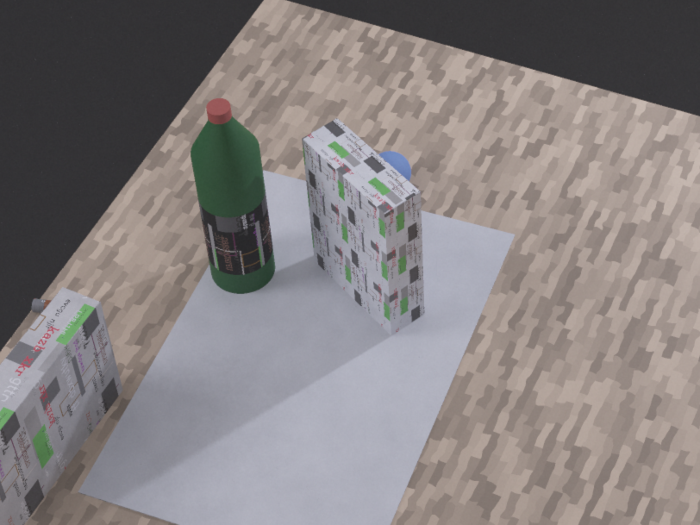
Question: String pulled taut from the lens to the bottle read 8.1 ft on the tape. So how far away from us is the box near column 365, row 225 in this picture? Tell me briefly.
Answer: It's 8 ft away.

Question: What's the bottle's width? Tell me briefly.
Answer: 0.3 ft wide.

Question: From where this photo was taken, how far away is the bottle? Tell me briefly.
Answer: 8.1 ft, as you mentioned.

